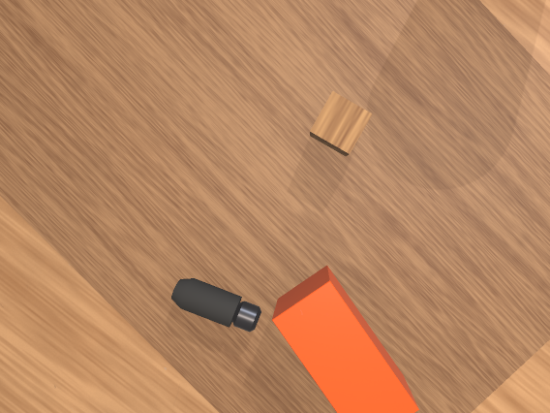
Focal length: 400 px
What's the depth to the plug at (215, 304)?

229 mm

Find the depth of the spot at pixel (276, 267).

242 mm

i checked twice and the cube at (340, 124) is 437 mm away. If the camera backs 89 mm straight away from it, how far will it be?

526 mm

